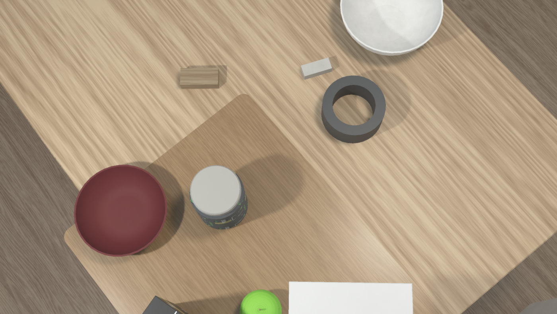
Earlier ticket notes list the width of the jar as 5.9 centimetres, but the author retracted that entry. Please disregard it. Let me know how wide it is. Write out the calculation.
Depth ≈ 110.8 cm
Endpoints: (197, 212), (241, 181)
Apparent size = √((241 - 197)² + (212 - 181)²) = 54 px
Focal length ≈ 690 px
Actual size = depth · apparent size / focal length = 110.8 · 54 / 690 = 8.7 cm
